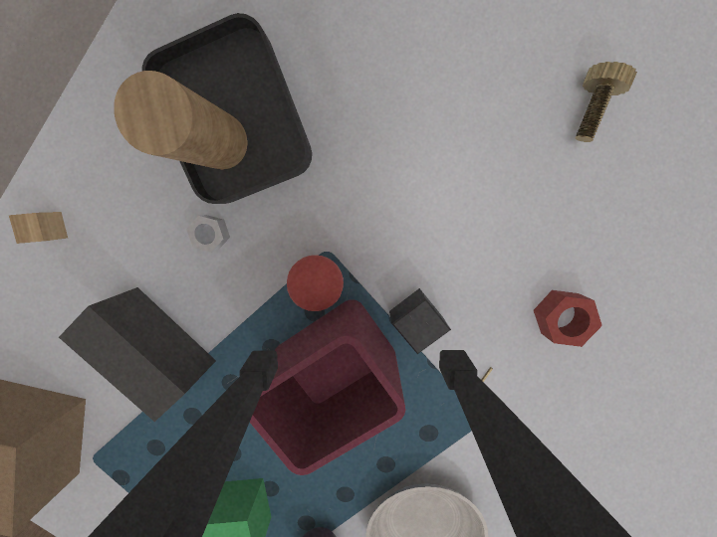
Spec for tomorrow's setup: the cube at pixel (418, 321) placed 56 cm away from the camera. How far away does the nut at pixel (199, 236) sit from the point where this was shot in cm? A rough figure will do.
27 cm.

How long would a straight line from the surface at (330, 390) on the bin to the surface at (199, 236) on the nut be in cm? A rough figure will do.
17 cm.

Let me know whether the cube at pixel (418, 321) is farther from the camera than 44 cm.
No.

